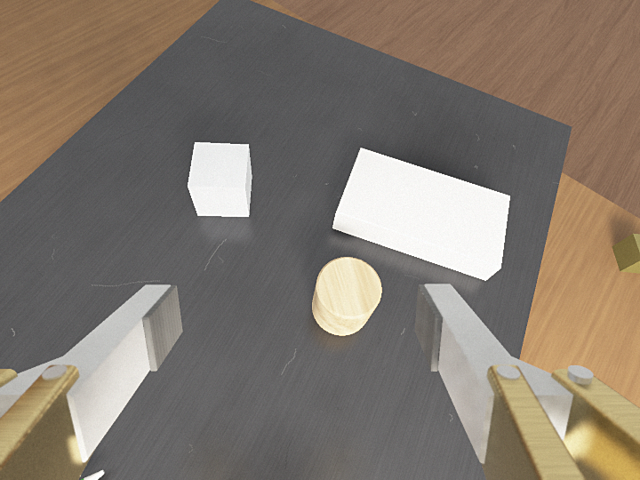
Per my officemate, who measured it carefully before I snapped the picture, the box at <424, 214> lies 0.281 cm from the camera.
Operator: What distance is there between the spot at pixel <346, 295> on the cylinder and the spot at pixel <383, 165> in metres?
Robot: approx. 0.115 m
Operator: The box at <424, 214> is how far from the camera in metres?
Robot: It looks closer to 0.281 m, so I'd double-check that 0.281 cm.
